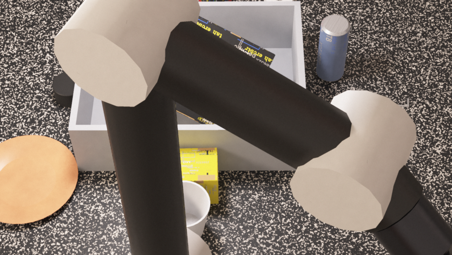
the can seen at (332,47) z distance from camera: 157 cm.
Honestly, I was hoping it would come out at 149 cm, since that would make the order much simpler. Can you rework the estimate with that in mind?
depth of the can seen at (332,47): 157 cm.
